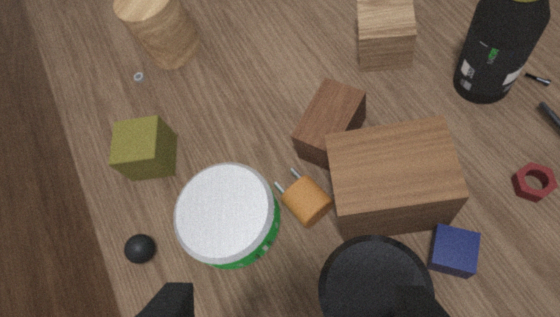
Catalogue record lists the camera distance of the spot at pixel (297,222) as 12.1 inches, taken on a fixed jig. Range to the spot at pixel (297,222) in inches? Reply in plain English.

The stated value is 12.1 inches.

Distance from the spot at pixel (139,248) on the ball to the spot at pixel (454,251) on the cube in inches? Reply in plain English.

8.6 inches

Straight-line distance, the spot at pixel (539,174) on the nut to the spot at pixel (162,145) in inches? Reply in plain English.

Straight line: 11.1 inches.

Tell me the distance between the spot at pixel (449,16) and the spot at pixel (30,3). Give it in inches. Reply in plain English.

I get 18.4 inches.

